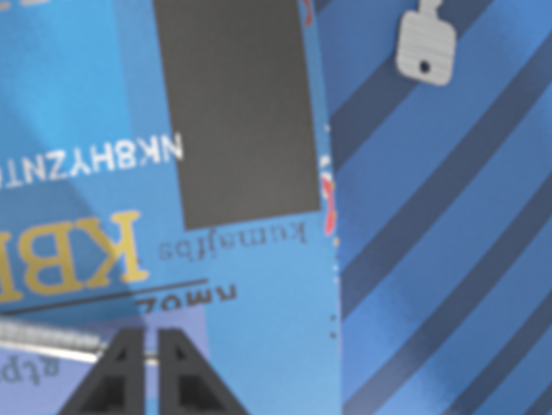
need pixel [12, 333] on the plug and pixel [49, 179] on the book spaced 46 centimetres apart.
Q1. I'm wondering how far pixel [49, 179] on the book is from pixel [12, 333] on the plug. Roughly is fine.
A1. Approximately 3 centimetres

